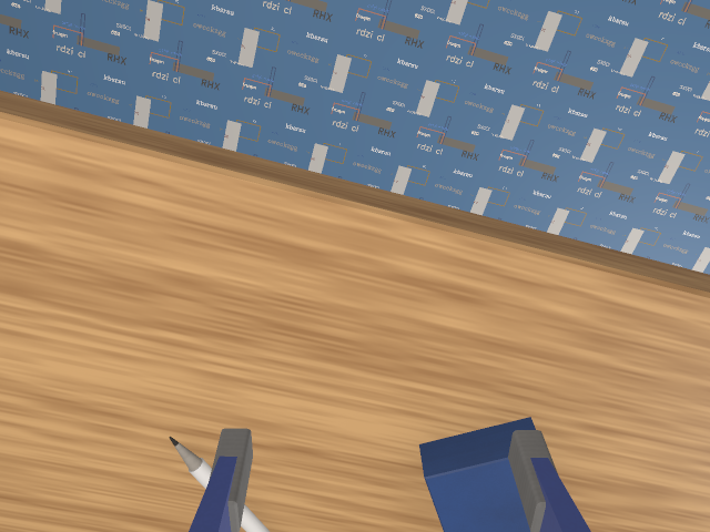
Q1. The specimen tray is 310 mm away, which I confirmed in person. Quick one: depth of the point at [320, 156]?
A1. 1086 mm

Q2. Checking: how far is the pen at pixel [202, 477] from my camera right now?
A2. 323 mm

